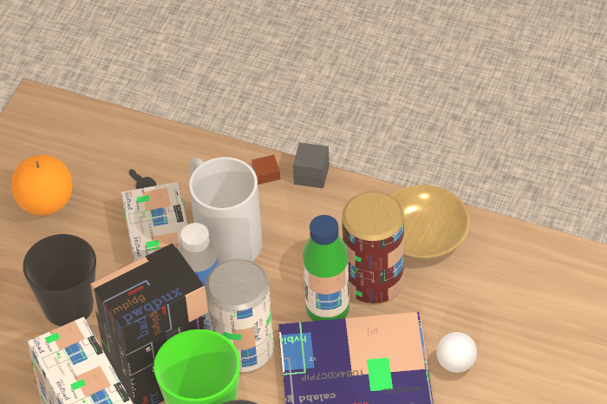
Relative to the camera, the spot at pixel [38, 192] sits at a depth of 2.4 m.
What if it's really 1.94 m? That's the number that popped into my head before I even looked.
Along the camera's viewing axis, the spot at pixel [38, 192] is 2.4 m out.
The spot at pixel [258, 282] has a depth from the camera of 2.22 m.
